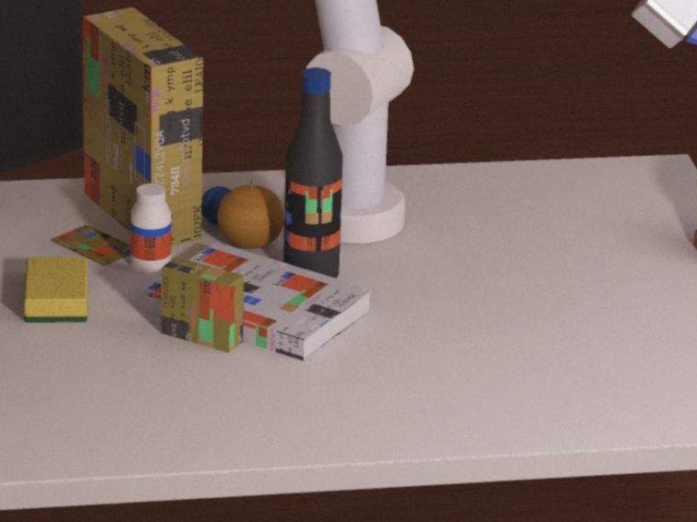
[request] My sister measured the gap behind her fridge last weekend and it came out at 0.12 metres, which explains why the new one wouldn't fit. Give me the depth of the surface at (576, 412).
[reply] 3.08 metres
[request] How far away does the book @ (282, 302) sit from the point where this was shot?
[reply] 3.22 metres
